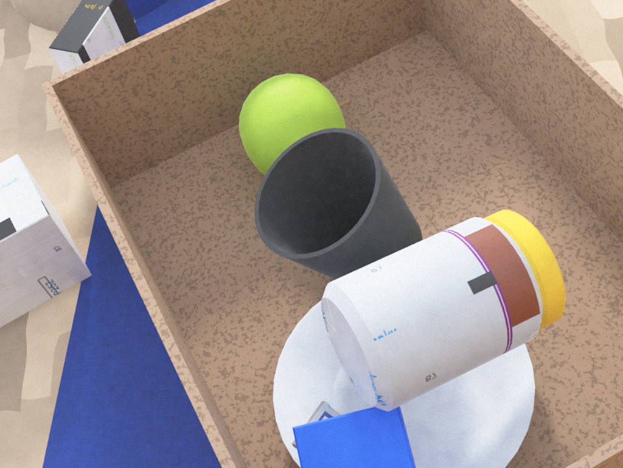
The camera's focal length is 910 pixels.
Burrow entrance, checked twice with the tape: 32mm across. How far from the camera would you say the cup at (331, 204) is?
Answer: 602mm
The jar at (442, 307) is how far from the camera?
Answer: 464mm
